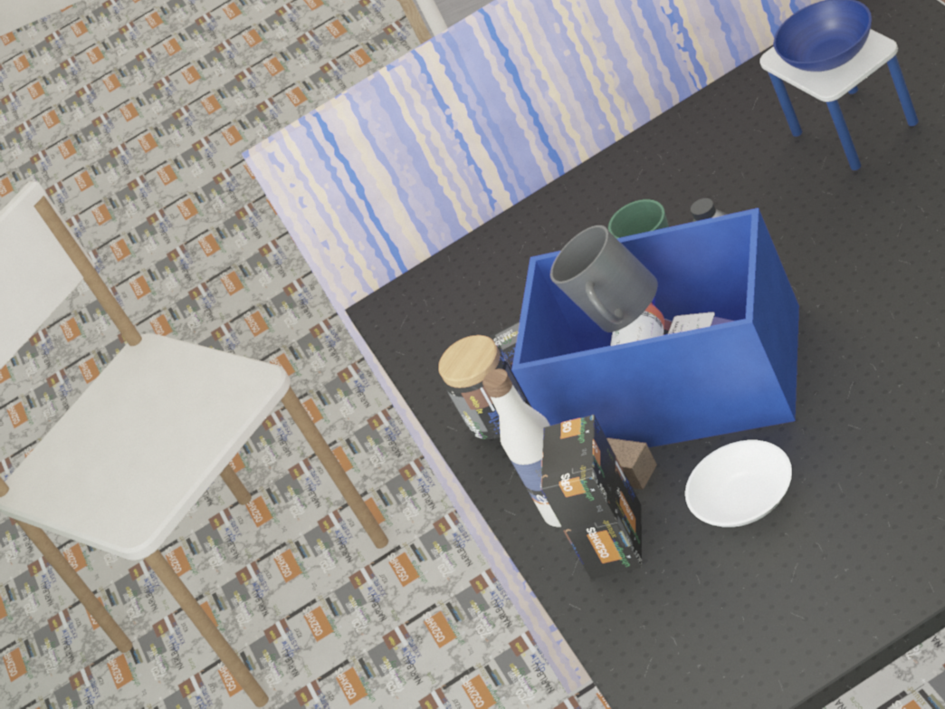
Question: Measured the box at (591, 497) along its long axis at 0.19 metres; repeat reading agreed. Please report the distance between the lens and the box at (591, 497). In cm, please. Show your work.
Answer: Physical size ≈ 19.0 cm (from the question)
Opposite edges: (553, 424), (629, 570)
Size in pixels = √((629 − 553)² + (570 − 424)²) = 165 px
Focal length ≈ 2190 px
Distance = focal length × physical size ÷ size in pixels = 2190 × 19.0 ÷ 165 = 252.2 cm
